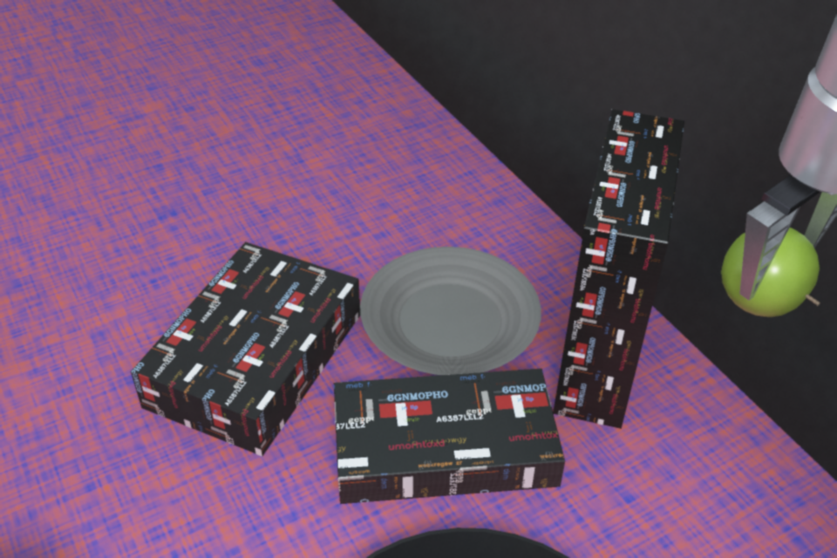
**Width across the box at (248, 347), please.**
12.9cm

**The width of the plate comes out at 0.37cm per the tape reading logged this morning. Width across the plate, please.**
About 16.6cm, going by the photo. Is 0.37cm a typo?

